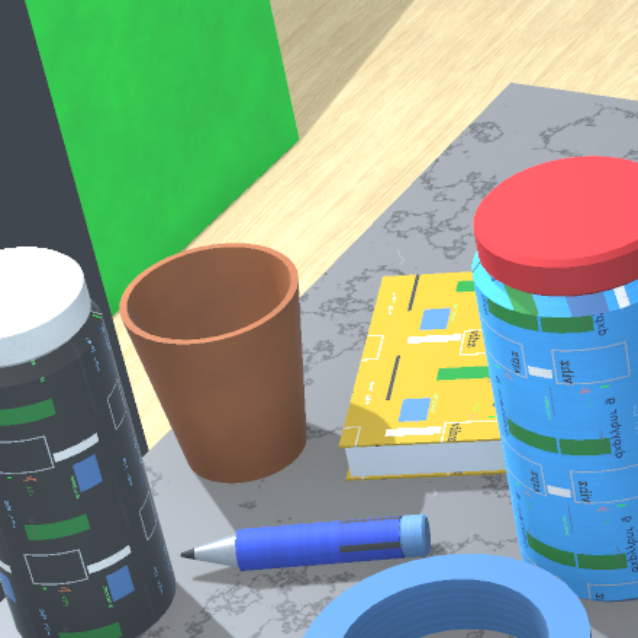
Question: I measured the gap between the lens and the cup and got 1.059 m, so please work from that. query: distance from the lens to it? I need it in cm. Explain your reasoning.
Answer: Distance: about 105.9 cm (from the question)
There's nothing to calculate: the depth is 105.9 cm.
